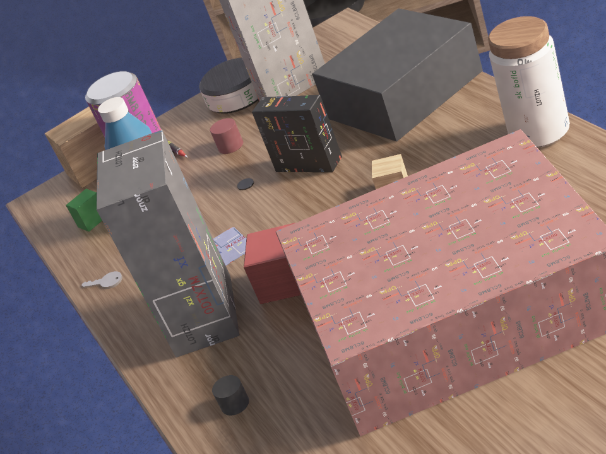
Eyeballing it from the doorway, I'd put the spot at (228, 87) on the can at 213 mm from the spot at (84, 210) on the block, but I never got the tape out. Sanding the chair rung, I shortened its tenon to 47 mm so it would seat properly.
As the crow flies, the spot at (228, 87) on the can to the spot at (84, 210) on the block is 249 mm.
